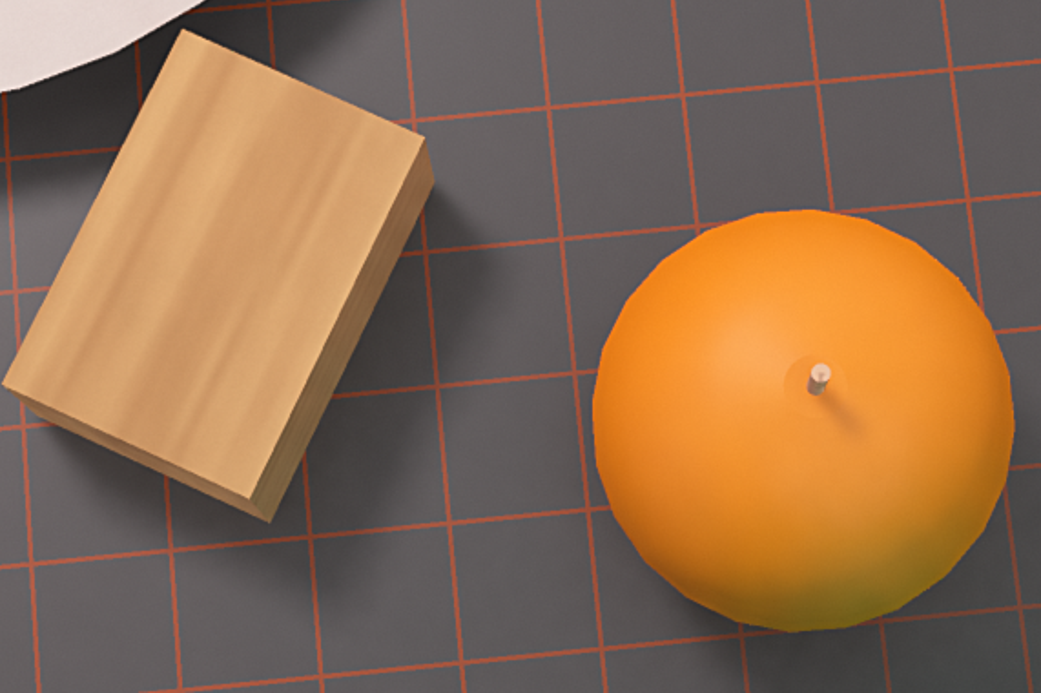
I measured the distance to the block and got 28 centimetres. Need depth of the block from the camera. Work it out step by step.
Distance ≈ 28.0 cm, as given
No estimate is needed, so the answer is 28.0 cm.
